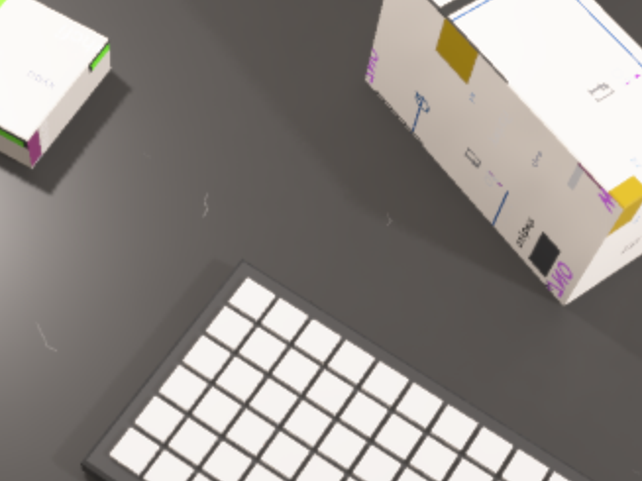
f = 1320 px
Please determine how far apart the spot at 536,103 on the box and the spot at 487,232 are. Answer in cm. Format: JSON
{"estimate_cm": 9.9}
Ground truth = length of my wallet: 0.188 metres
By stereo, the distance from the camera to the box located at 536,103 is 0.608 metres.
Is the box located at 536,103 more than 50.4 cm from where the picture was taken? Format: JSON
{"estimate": true}
